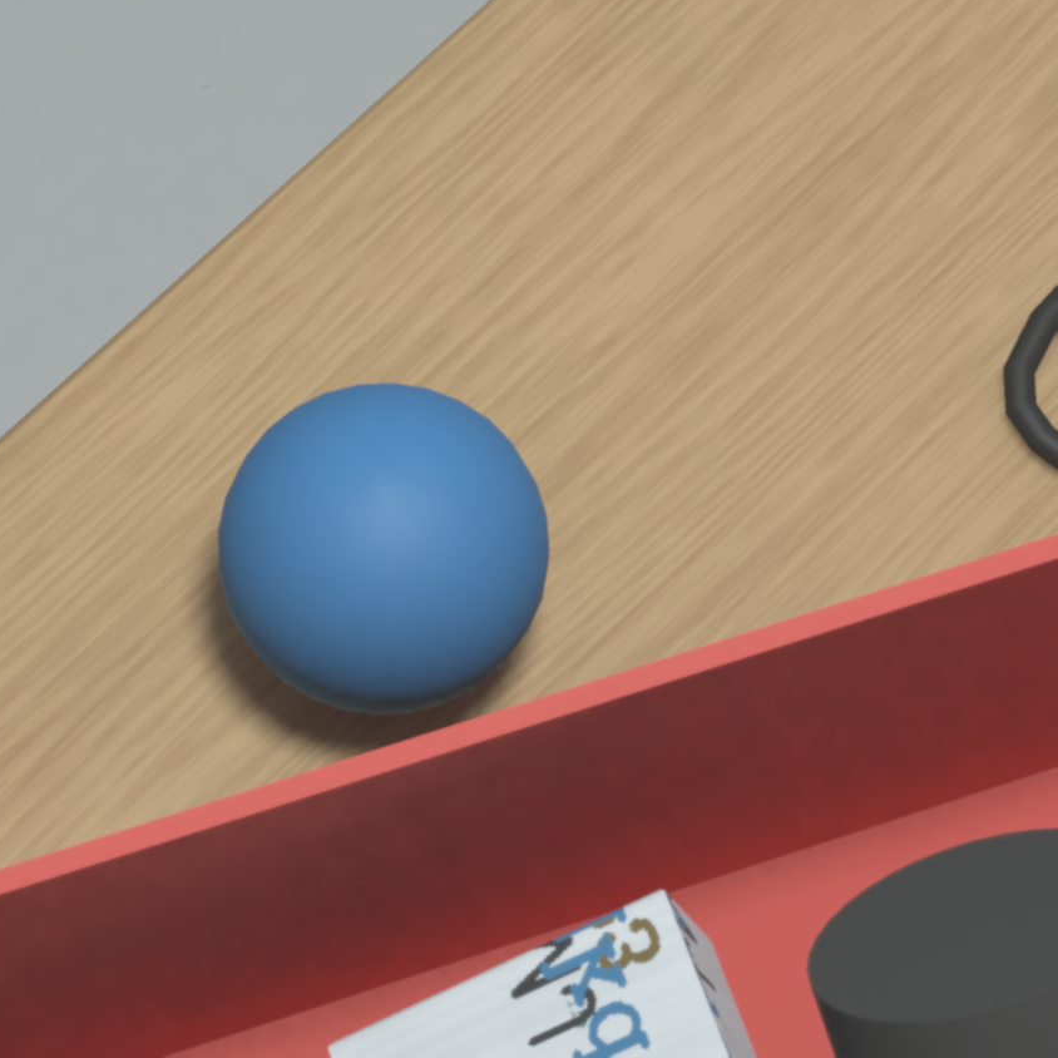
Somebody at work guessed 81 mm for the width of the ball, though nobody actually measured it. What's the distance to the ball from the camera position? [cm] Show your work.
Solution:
True span ≈ 6.6 cm
Edge pixels: (218, 548), (548, 548)
Span in pixels = 548 - 218 = 330 px
Focal length ≈ 4780 px
Depth = focal length · true span / span in pixels = 4780 · 6.6 / 330 = 95.6 cm
